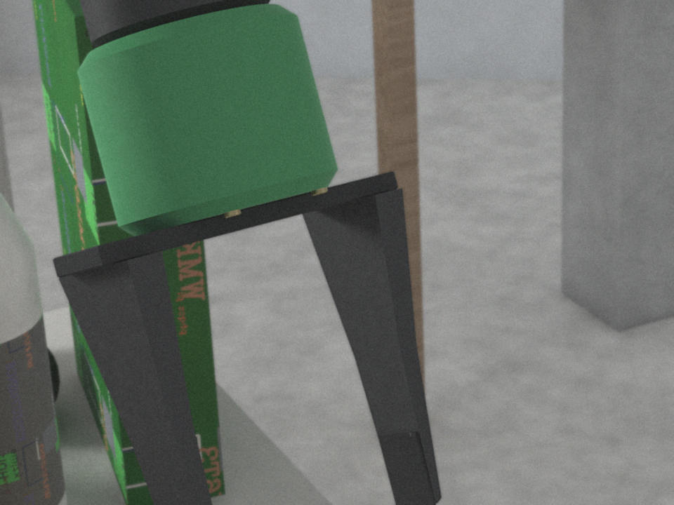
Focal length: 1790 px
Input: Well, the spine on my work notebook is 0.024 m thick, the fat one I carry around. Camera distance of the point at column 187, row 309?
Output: 0.998 m
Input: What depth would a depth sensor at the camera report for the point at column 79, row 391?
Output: 1.177 m
